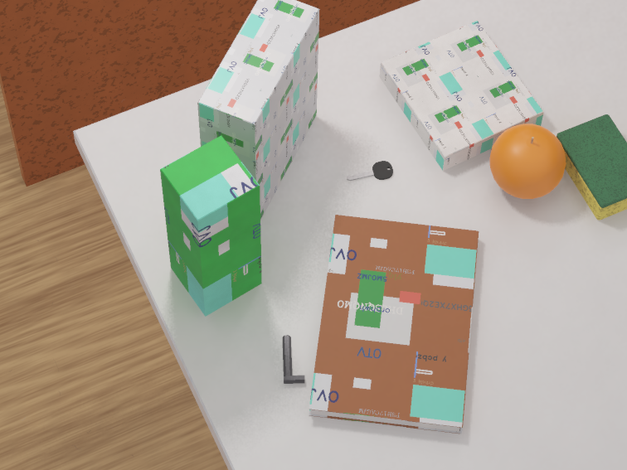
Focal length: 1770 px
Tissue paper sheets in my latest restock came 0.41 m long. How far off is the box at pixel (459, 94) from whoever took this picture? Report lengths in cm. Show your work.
True size ~ 13.3 cm
Edge pixels: (413, 125), (507, 62)
Size in pixels = sqrt((507 - 413)**2 + (125 - 62)**2) = 113 px
Depth = focal length * true size / size in pixels = 1770 * 13.3 / 113 = 208.3 cm
